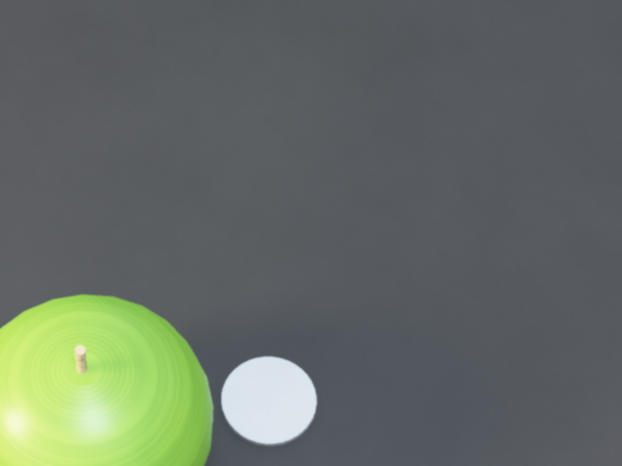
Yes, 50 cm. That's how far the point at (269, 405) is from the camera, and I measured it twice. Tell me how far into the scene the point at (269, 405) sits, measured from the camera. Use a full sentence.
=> The distance between the lens and the point at (269, 405) is 50 cm.
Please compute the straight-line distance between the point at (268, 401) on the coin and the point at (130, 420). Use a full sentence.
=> Taking depth into account, the point at (268, 401) on the coin and the point at (130, 420) are 6.9 cm apart.
